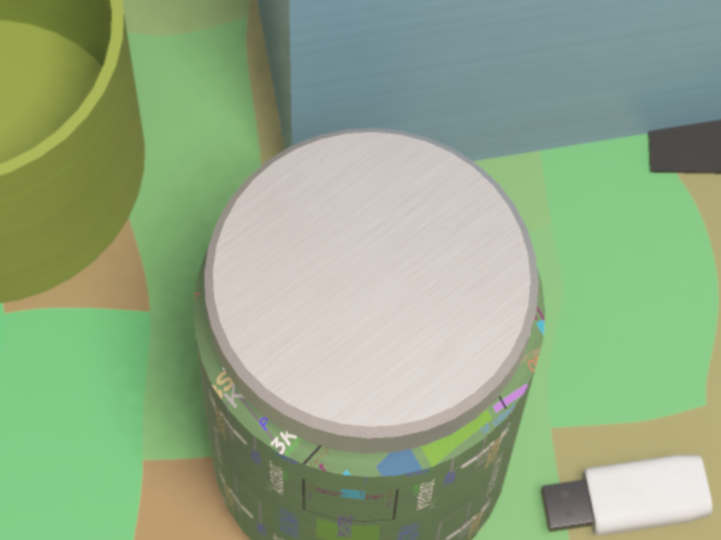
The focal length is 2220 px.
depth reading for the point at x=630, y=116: 631 millimetres
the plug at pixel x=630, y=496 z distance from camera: 592 millimetres
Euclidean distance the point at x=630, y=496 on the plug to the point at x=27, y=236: 174 millimetres
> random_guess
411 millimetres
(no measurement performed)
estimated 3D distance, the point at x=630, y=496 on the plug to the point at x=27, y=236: 174 millimetres
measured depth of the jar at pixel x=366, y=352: 483 millimetres
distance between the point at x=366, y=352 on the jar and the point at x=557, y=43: 134 millimetres
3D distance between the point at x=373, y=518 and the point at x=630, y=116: 165 millimetres
